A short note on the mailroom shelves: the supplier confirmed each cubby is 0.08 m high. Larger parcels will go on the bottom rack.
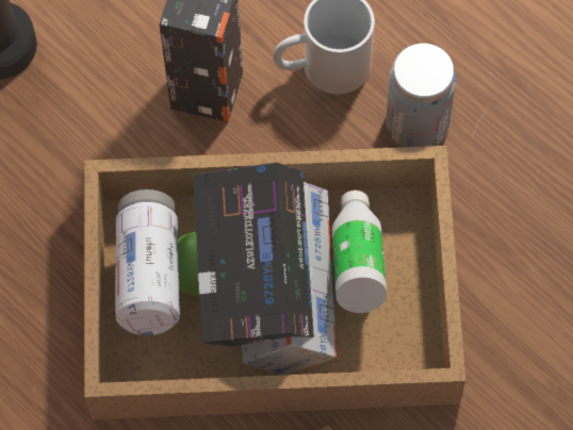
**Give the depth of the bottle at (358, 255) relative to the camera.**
Depth: 2.01 m.

